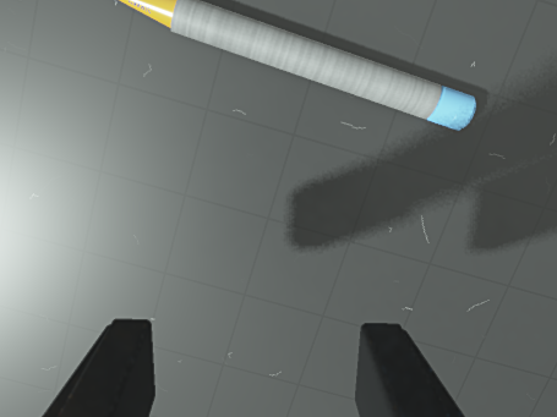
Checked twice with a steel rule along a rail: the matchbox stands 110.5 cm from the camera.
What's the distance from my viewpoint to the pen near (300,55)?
Approx. 13.9 cm
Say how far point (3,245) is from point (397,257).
Approx. 12.3 cm
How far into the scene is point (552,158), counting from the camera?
Approx. 15.8 cm
